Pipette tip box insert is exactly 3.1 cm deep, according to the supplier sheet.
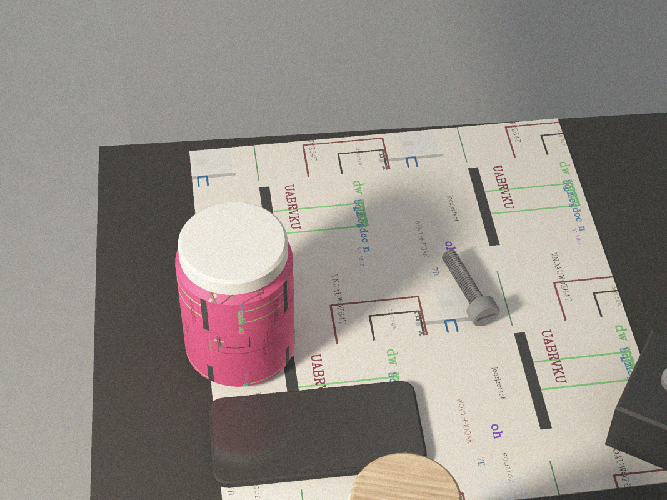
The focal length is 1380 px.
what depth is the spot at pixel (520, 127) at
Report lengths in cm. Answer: 117.8 cm
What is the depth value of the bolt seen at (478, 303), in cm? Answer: 102.3 cm
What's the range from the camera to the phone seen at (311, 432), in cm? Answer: 96.4 cm
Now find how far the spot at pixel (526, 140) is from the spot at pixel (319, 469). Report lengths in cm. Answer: 37.4 cm
